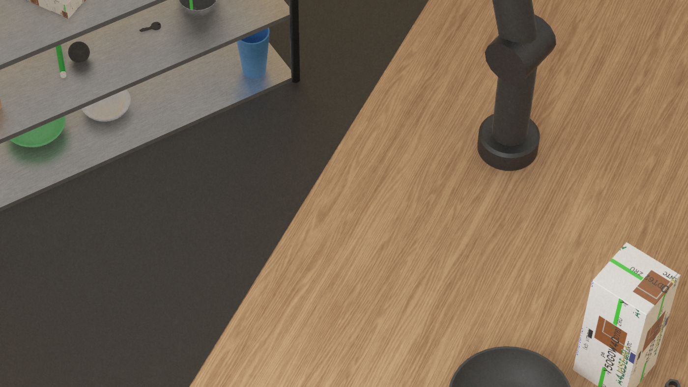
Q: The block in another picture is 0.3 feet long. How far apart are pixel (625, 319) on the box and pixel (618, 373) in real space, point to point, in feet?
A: approx. 0.3 feet
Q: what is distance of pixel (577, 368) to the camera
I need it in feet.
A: approx. 6.6 feet
